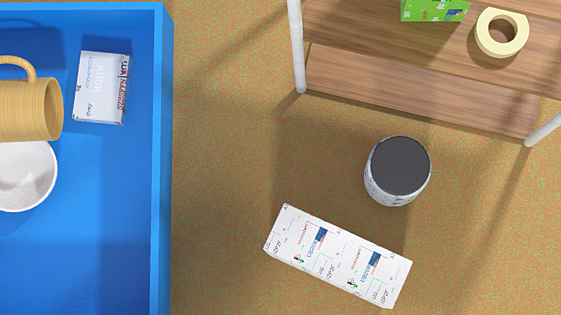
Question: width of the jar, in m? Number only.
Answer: 0.08

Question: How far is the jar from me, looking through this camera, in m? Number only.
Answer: 1.44

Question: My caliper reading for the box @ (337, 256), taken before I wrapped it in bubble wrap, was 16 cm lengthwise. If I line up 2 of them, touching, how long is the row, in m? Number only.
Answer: 0.32

